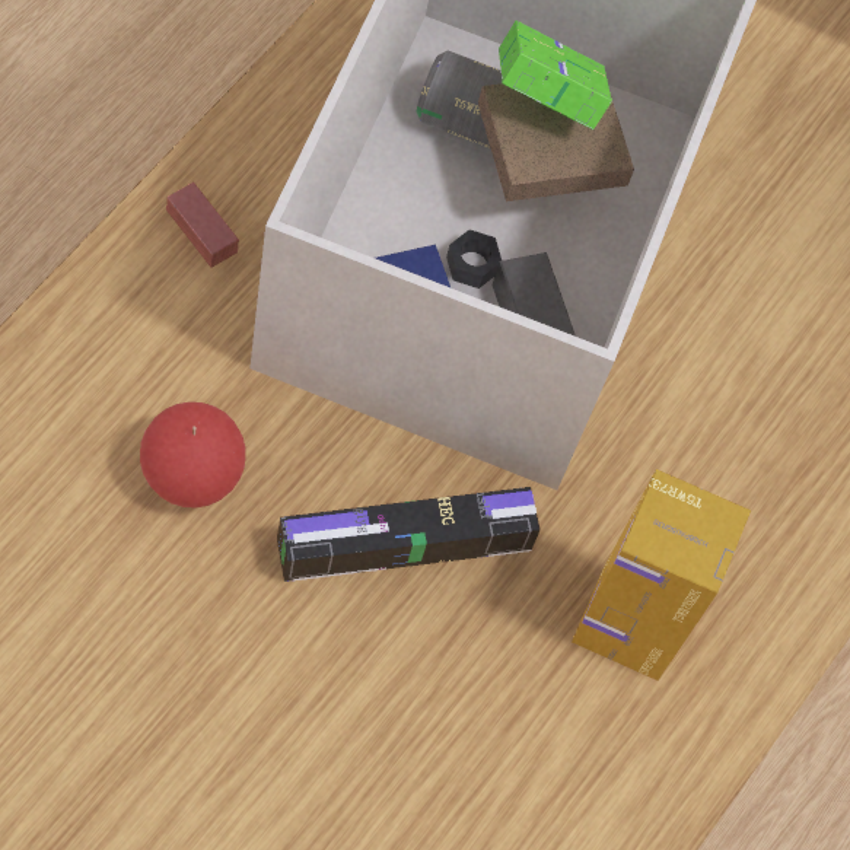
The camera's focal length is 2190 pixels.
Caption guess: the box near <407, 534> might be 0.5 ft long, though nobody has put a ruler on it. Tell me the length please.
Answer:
0.6 ft
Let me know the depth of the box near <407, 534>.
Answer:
5.4 ft
